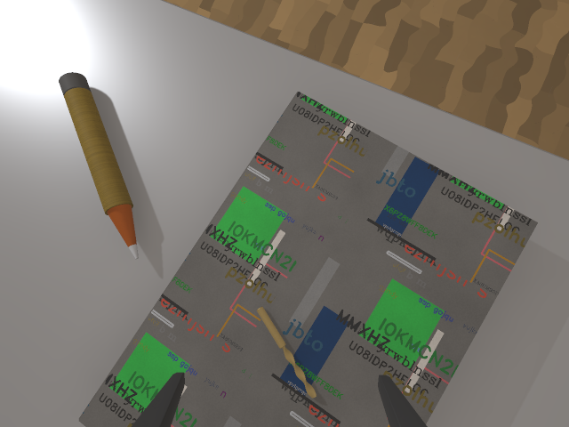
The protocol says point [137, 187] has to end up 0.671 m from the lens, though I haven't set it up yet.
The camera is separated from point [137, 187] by 0.239 m.
